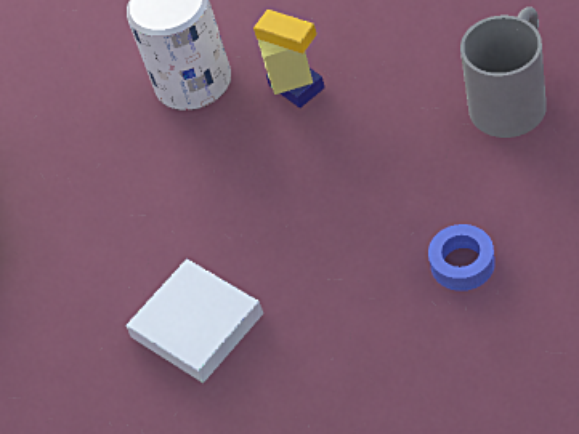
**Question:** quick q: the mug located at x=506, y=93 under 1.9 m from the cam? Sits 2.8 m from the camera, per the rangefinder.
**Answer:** no

